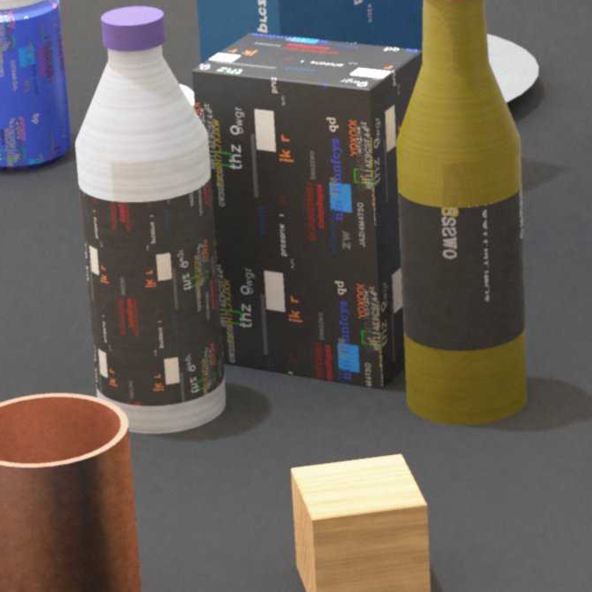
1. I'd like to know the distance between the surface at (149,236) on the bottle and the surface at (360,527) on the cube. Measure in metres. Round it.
0.2 meters.
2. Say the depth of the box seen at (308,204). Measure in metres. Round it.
1.4 meters.
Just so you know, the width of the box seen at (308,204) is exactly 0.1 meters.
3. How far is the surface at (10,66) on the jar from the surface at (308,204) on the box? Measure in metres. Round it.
0.4 meters.
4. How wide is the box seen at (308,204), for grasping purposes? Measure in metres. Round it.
0.1 meters.
